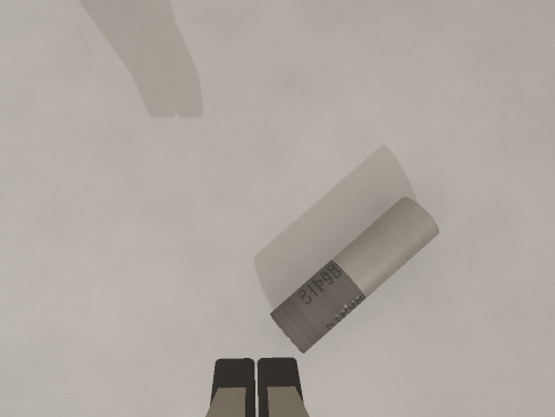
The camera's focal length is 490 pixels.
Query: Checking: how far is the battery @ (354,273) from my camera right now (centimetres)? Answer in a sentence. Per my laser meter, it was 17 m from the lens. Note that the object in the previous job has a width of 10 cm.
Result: It looks closer to 17 cm, so I'd double-check that 17 m.
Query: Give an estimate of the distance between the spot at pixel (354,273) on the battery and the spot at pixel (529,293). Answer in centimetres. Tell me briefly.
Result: The distance is about 7.1 cm.
